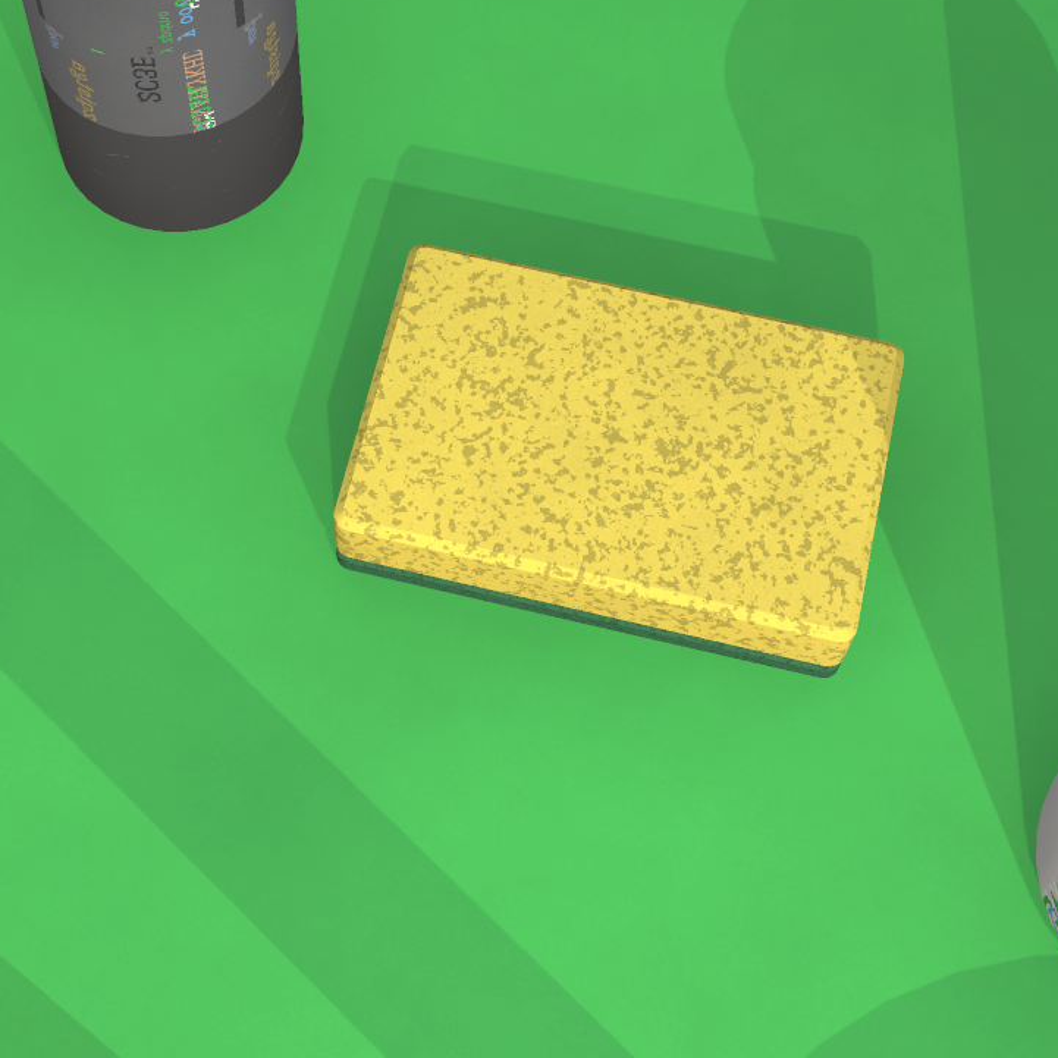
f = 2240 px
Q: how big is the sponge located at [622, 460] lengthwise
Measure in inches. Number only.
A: 4.4
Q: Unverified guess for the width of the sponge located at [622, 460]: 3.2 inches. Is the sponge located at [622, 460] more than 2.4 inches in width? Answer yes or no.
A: yes
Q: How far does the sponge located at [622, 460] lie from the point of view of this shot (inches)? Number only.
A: 18.9
